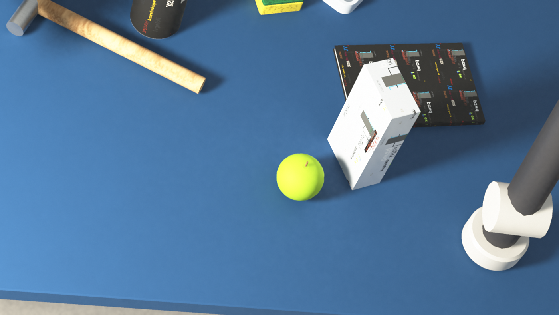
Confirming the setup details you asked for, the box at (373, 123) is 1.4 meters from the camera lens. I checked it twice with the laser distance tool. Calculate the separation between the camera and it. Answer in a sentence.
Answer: No need to estimate: it's 1.4 meters.
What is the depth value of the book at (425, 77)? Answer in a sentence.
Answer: That's 1.57 meters.
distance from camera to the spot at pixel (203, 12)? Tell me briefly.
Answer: 1.56 meters.
